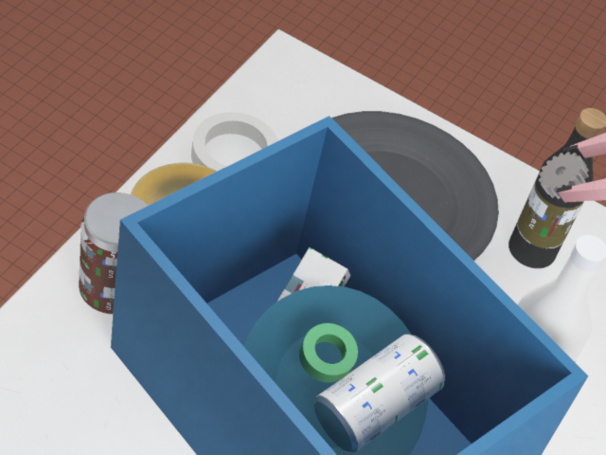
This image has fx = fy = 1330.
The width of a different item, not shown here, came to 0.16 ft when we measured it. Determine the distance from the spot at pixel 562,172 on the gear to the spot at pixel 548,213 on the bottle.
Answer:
0.4 ft
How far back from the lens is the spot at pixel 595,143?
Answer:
4.5 ft
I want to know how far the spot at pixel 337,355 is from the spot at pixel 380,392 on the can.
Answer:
0.3 ft
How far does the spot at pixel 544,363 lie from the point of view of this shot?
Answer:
4.1 ft
